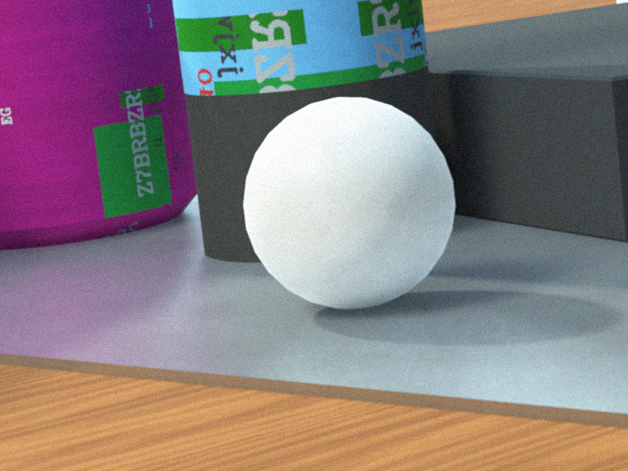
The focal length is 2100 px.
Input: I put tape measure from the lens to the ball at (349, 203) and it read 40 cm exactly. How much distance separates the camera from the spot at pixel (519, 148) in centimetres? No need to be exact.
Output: 49
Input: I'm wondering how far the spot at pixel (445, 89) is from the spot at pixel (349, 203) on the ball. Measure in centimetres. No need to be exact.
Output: 12
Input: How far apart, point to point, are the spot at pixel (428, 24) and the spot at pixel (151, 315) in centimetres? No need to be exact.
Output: 85
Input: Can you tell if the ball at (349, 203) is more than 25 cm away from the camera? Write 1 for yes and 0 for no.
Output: 1
